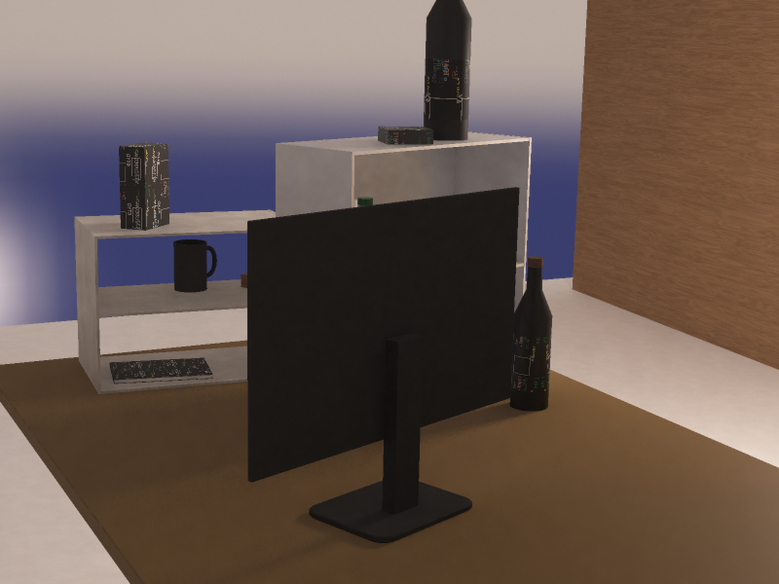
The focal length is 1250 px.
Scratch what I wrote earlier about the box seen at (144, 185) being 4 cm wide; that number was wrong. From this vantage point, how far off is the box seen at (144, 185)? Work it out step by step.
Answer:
True size ≈ 10.6 cm
Opposite edges: (120, 186), (169, 185)
Apparent size = √((169 - 120)² + (186 - 185)²) = 49 px
Depth = focal length · true size / apparent size = 1250 · 10.6 / 49 = 270.4 cm
